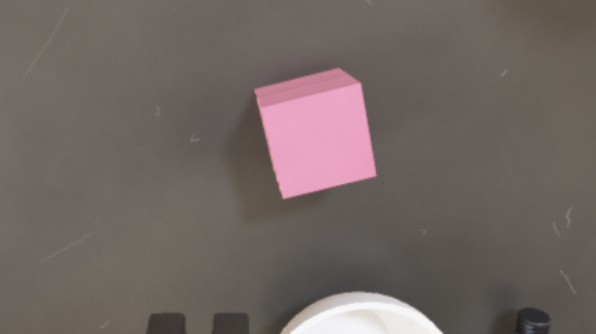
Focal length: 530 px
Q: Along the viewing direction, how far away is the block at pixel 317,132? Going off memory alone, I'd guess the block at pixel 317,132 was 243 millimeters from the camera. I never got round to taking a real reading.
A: approx. 187 millimeters
